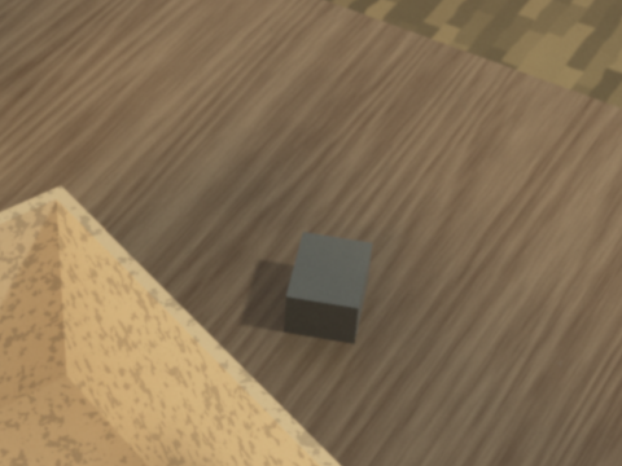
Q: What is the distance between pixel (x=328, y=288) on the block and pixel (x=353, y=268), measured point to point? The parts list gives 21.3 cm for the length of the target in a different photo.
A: 1.2 cm
